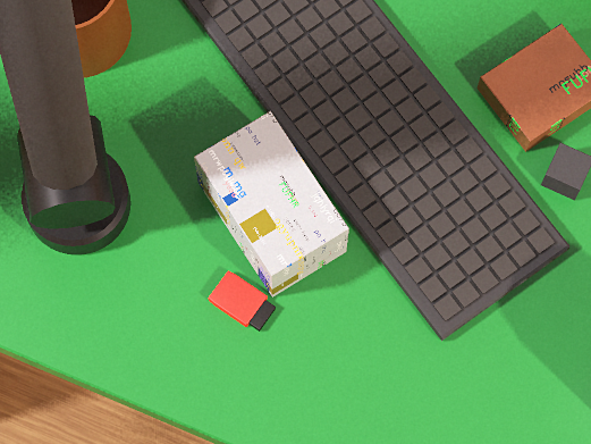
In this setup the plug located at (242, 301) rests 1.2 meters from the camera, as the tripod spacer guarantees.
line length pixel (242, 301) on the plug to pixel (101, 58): 0.19 meters.
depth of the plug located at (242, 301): 1.2 meters.
